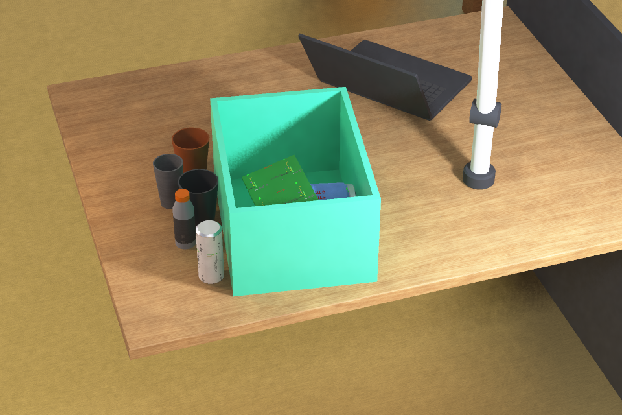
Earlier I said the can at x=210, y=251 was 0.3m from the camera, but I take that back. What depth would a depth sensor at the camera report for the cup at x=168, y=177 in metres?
2.88

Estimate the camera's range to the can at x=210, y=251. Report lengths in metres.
2.69

